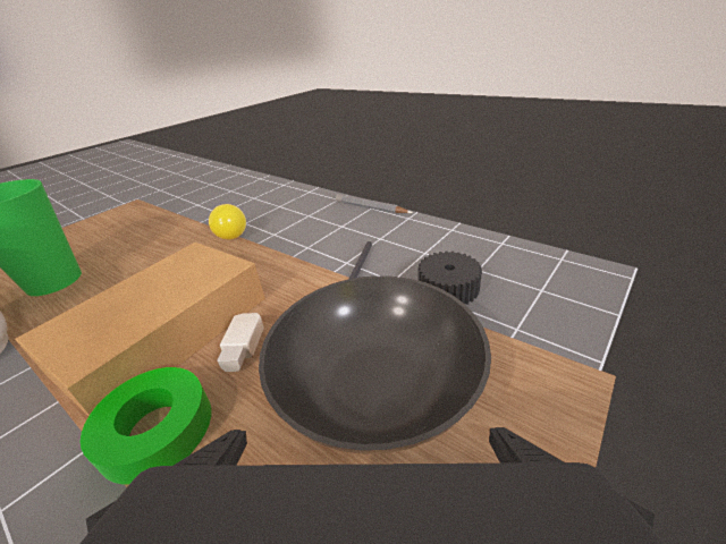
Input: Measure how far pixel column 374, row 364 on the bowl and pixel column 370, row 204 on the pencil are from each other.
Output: 255 millimeters
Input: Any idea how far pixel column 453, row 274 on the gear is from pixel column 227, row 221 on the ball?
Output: 248 millimeters
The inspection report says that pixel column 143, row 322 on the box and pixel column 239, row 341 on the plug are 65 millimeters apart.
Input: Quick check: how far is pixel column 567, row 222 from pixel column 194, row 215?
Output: 1734 millimeters
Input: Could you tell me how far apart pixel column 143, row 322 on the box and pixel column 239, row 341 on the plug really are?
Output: 65 millimeters
